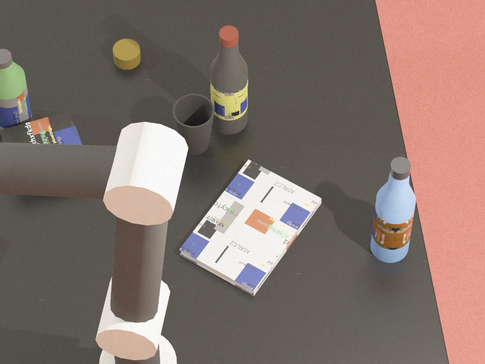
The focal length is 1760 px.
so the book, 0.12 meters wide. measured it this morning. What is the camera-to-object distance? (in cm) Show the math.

Physical span = 12.0 cm (as stated)
Opposite edges: (216, 201), (285, 252)
Apparent span = √((285 − 216)² + (252 − 201)²) = 86 px
Depth = focal length × physical span ÷ apparent span = 1760 × 12.0 ÷ 86 = 245.6 cm
